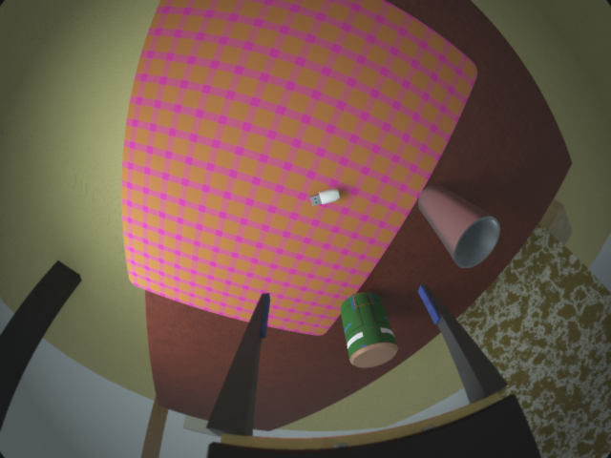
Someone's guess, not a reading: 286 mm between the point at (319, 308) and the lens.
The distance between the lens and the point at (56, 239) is 981 mm.
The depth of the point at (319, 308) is 394 mm.
